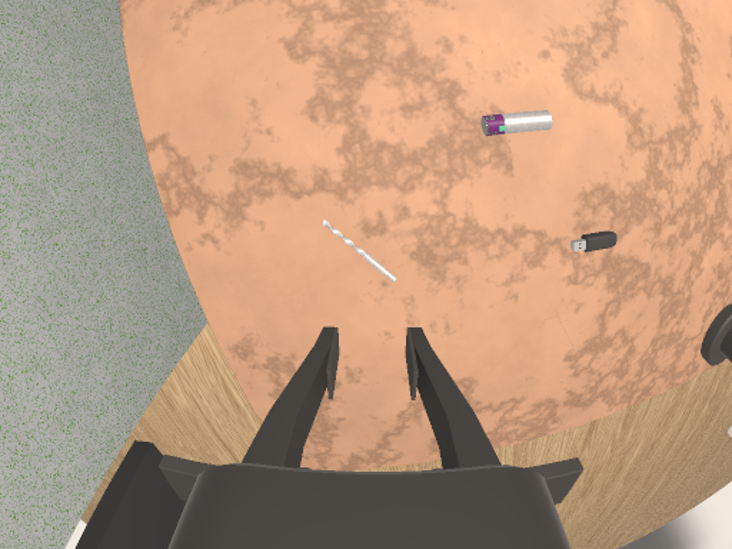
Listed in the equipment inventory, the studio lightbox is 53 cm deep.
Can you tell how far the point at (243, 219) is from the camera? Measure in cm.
24.6 cm.

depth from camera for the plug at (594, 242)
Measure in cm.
23.4 cm.

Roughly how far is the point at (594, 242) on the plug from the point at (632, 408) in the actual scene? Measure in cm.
162.4 cm.

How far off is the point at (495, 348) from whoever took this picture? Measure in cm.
28.9 cm.

